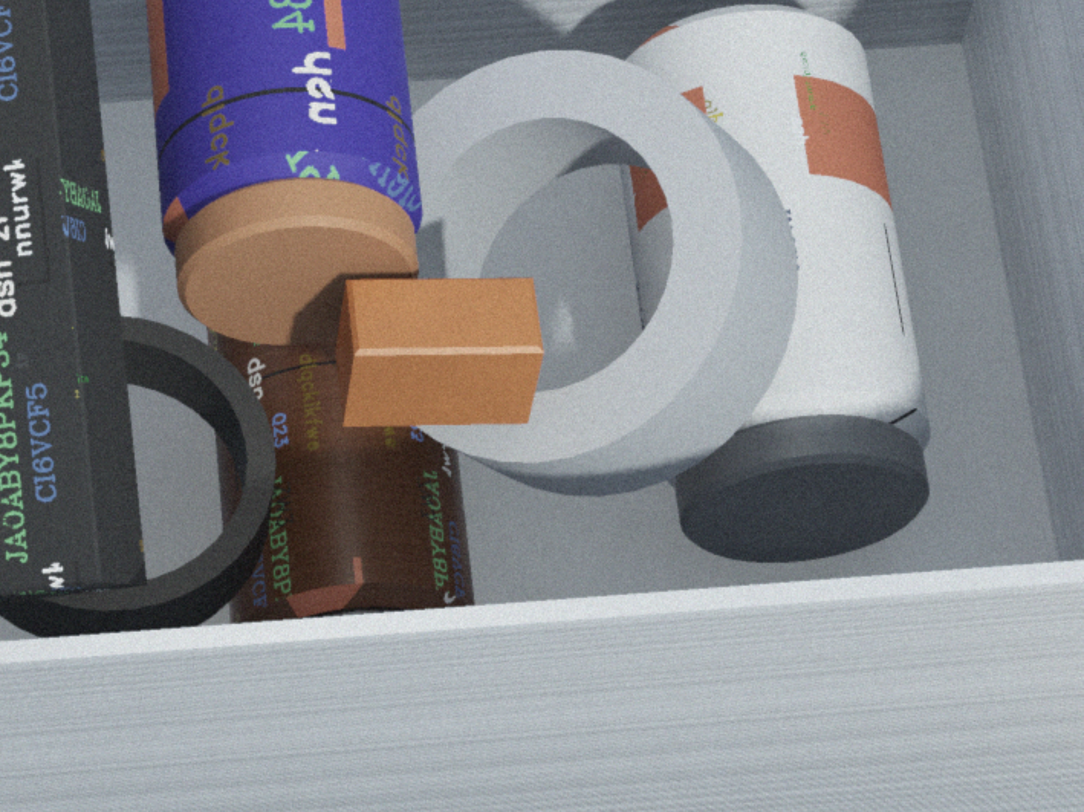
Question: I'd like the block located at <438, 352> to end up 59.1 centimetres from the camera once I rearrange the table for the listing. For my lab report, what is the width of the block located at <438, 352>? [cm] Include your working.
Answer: Depth ≈ 102.4 cm
Endpoints: (335, 353), (541, 350)
Size in pixels = √((541 − 335)² + (353 − 350)²) = 206 px
Focal length ≈ 3940 px
Real size = depth × size in pixels / focal length = 102.4 × 206 / 3940 = 5.4 cm
